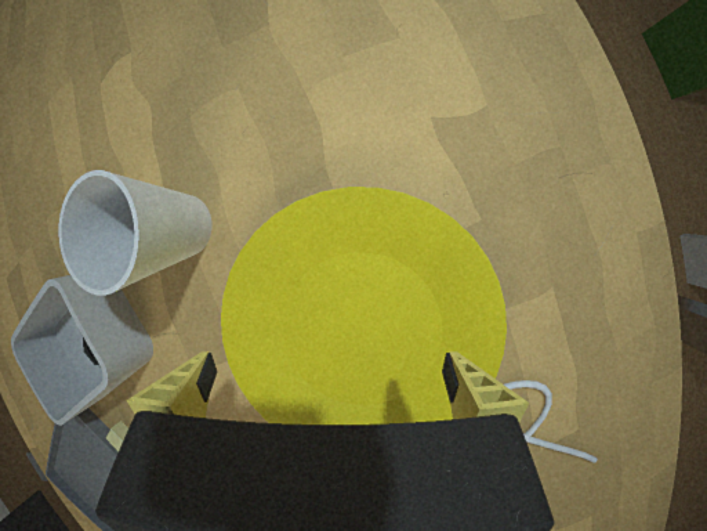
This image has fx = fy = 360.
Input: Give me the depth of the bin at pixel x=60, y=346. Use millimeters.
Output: 295 mm
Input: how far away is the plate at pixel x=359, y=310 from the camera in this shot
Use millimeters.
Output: 256 mm
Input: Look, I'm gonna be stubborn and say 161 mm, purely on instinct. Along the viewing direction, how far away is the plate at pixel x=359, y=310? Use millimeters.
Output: 256 mm
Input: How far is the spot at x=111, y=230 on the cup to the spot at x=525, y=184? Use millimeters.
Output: 294 mm
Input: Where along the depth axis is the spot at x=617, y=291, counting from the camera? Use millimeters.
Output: 237 mm
